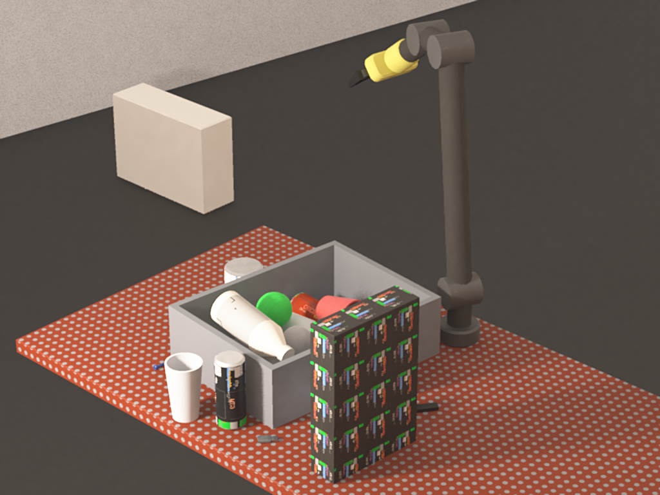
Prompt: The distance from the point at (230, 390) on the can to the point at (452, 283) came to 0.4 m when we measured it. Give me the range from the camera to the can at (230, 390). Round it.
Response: About 2.5 m

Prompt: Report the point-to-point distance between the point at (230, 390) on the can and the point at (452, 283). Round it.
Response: 0.4 m

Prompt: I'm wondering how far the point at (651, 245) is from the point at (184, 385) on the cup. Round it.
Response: About 2.1 m

